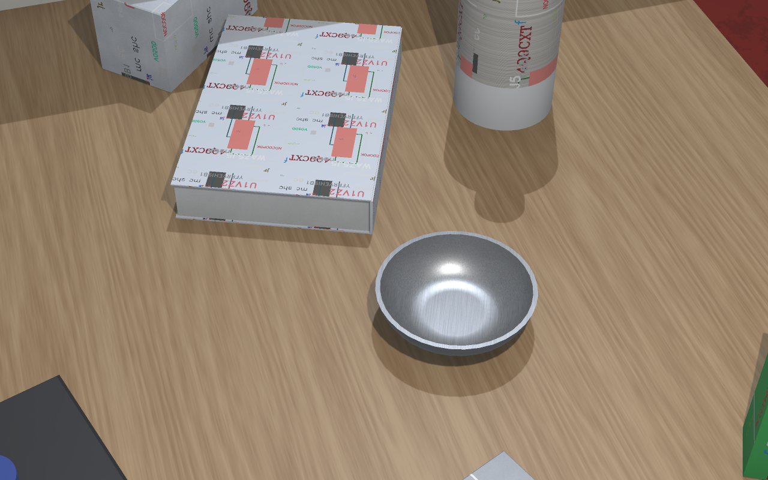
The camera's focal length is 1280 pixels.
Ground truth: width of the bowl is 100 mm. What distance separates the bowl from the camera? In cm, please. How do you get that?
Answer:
True size ≈ 10.0 cm (from the question)
Opposite edges: (375, 293), (537, 293)
Size in the image = 537 - 375 = 162 px
Depth = focal length * true size / size in the image = 1280 * 10.0 / 162 = 79.0 cm
